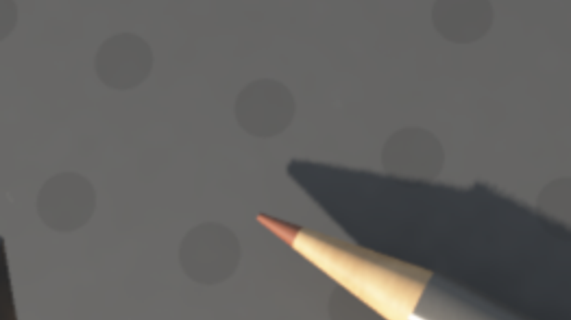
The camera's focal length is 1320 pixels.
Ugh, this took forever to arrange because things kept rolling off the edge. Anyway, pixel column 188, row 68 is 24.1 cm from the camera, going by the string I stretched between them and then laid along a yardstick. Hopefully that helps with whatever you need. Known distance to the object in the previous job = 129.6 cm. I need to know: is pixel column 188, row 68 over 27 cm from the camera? Nope.
